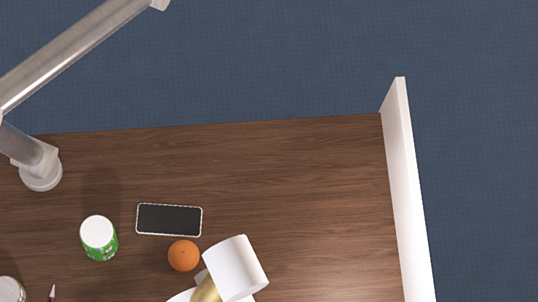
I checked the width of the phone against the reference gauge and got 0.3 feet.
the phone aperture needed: 0.3 feet.
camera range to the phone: 10.2 feet.
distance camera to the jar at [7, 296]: 9.6 feet.
